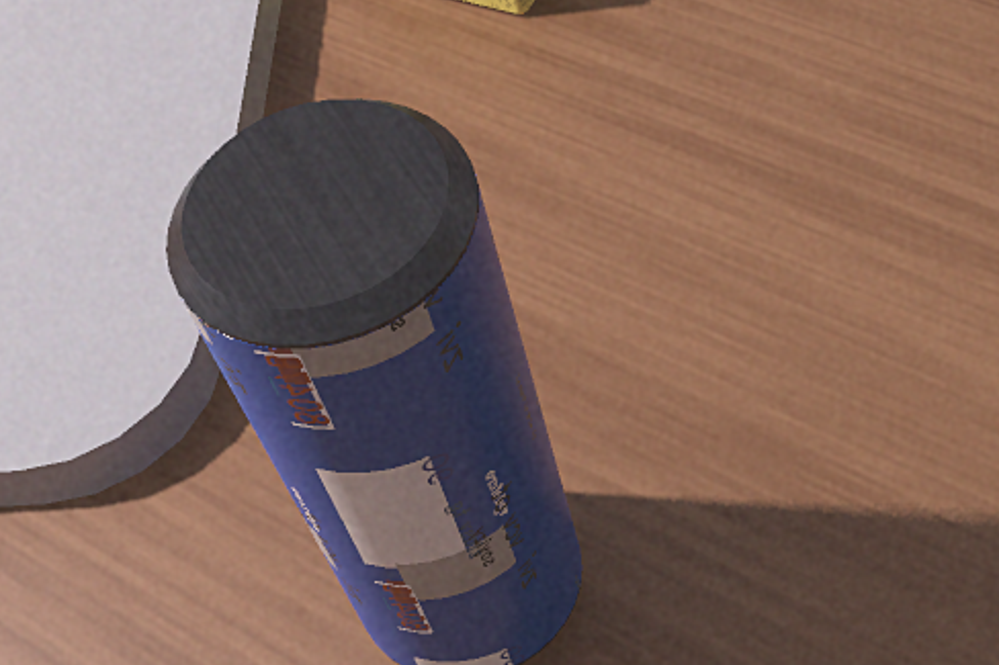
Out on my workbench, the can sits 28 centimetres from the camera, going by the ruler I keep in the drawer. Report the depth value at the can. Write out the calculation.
Distance = 28.0 cm, as given
So the depth is 28.0 cm.
